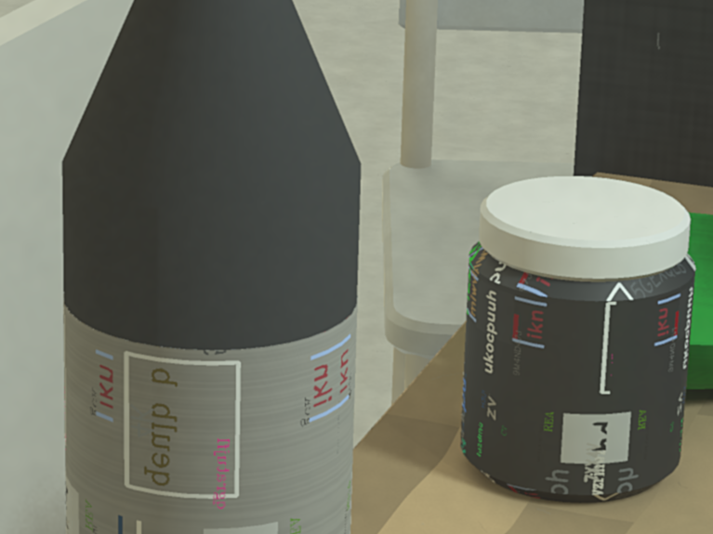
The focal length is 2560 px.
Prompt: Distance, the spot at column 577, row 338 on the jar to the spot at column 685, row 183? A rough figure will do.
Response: 38 centimetres

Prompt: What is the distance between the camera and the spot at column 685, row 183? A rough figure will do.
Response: 124 centimetres

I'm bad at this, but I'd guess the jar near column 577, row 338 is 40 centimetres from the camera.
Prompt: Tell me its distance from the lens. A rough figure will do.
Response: 87 centimetres

